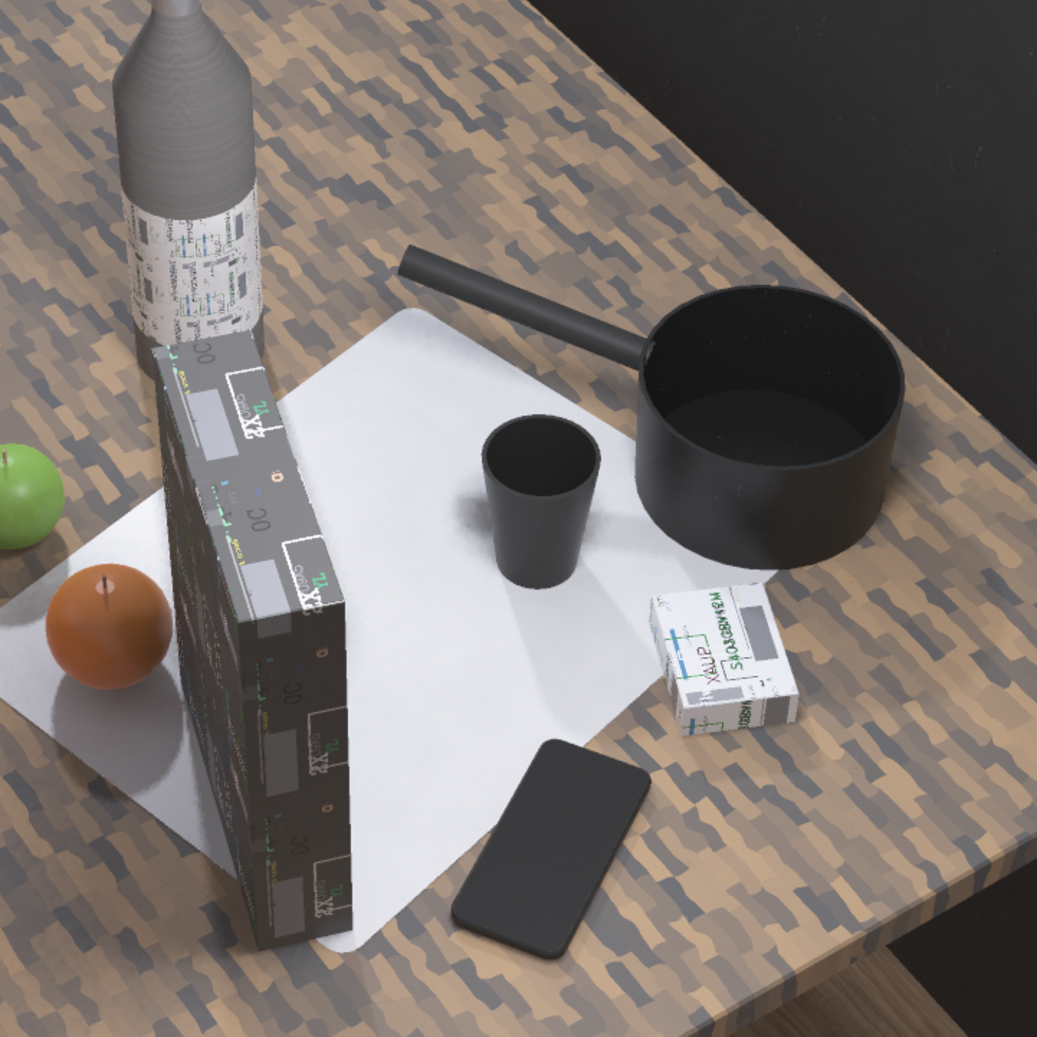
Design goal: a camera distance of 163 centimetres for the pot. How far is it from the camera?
Its depth is about 202 centimetres.
